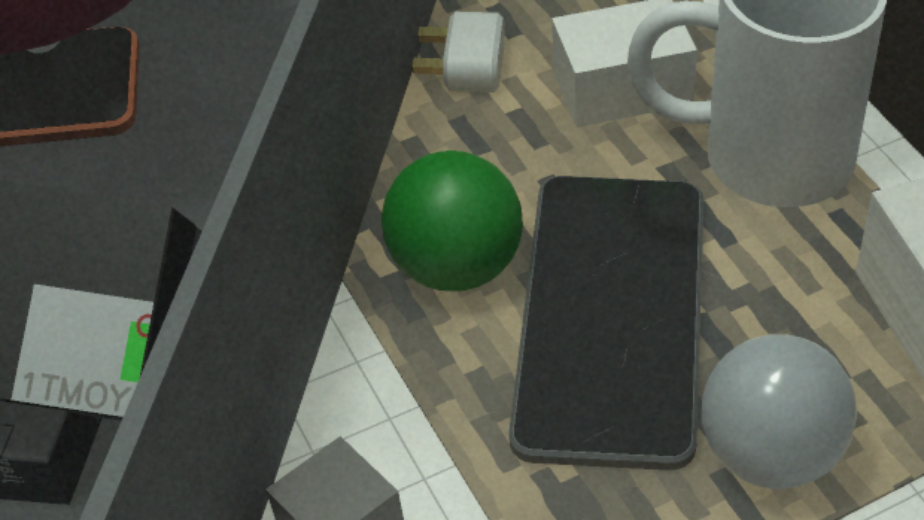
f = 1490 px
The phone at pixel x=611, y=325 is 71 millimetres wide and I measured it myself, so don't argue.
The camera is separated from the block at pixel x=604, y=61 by 662 millimetres.
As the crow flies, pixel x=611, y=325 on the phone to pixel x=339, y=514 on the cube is 142 millimetres.
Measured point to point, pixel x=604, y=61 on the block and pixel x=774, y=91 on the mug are 94 millimetres apart.
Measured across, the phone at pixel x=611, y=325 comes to 71 millimetres.
